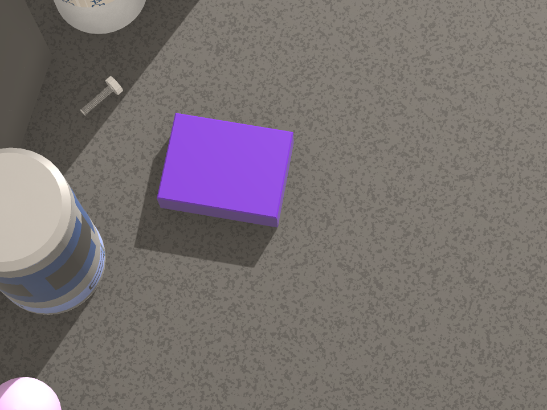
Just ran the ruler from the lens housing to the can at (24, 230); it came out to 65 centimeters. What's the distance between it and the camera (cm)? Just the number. 65
